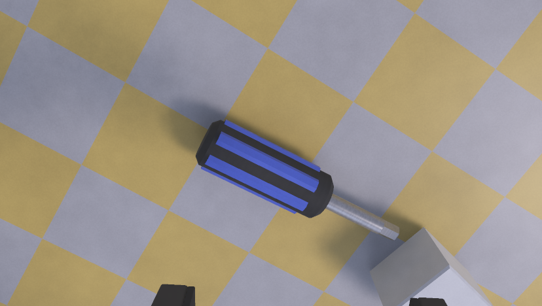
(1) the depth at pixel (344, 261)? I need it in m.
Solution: 0.276
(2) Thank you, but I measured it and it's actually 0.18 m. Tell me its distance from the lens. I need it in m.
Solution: 0.18
